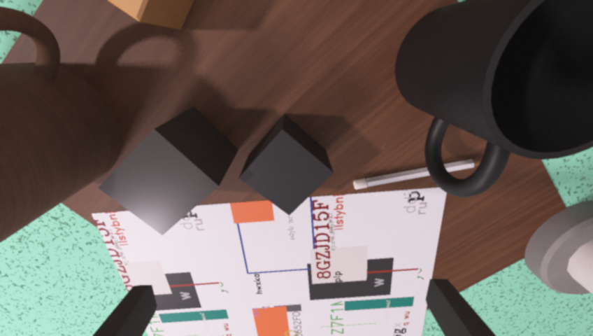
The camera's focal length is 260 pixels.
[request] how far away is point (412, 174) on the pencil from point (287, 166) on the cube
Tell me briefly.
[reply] Straight line: 10.4cm.
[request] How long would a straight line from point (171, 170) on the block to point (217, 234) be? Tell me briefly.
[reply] 10.7cm or so.
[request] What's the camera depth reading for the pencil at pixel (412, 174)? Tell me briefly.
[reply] Approximately 20.4cm.
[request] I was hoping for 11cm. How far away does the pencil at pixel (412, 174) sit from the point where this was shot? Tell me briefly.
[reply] The pencil at pixel (412, 174) sits about 20.4cm away.
